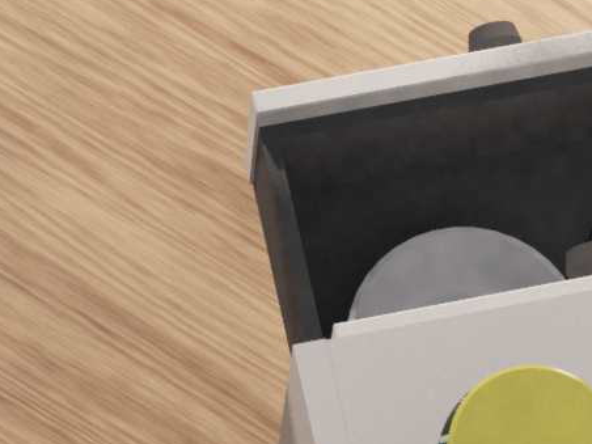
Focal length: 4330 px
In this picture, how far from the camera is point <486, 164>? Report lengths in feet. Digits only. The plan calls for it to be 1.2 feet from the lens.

7.2

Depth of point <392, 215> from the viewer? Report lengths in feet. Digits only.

7.2

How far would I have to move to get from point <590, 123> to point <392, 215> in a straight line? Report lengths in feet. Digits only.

0.4

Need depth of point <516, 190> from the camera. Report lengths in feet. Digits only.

7.2

